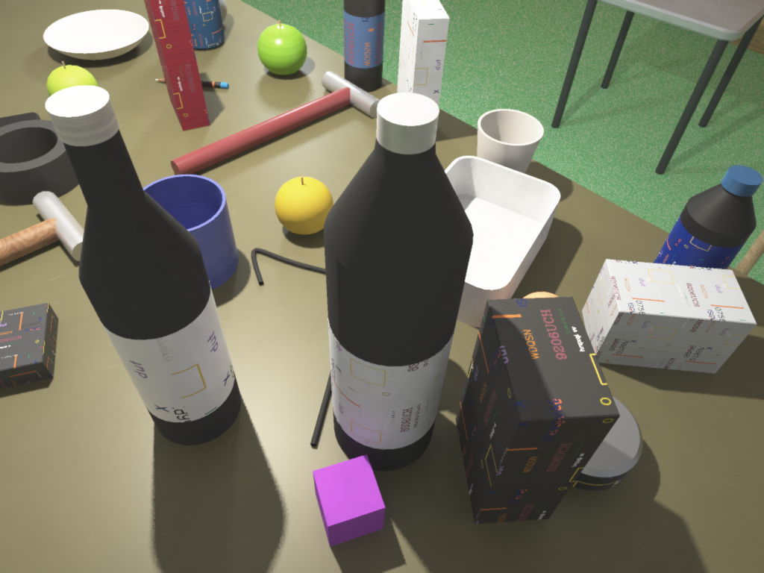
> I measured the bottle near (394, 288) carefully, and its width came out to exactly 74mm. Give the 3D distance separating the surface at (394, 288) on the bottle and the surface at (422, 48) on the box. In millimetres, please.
446mm
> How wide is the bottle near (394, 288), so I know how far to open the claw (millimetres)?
74mm
